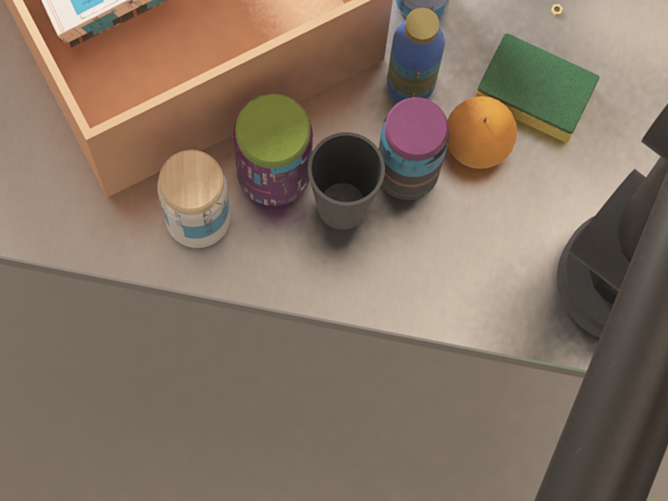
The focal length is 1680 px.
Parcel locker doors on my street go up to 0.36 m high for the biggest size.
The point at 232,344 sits 2.39 m from the camera.
